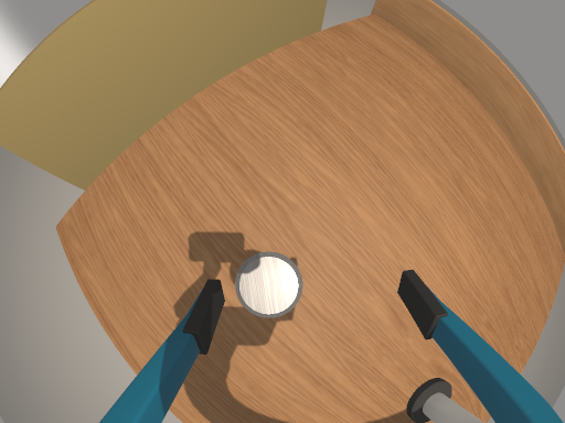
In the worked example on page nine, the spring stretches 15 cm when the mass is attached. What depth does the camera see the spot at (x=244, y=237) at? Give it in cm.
The camera is 31.1 cm from the spot at (x=244, y=237).
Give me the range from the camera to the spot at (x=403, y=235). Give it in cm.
Roughly 32.1 cm from the viewpoint.
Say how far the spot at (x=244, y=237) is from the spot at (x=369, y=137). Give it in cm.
Straight line: 25.5 cm.
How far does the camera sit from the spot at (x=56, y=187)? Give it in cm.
Somewhere near 110.5 cm.
